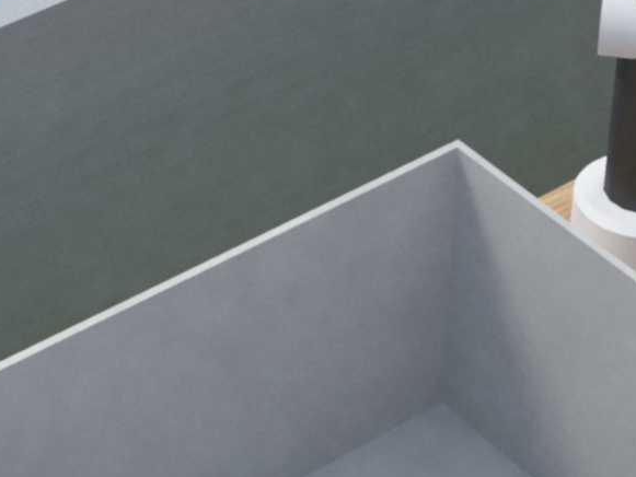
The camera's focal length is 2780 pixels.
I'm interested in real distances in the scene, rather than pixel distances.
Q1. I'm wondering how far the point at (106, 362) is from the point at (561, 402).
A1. 0.24 m

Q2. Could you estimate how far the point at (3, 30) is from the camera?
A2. 1.46 m

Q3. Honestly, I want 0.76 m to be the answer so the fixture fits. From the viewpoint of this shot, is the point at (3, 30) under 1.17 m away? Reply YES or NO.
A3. NO

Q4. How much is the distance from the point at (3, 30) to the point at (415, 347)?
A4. 0.28 m

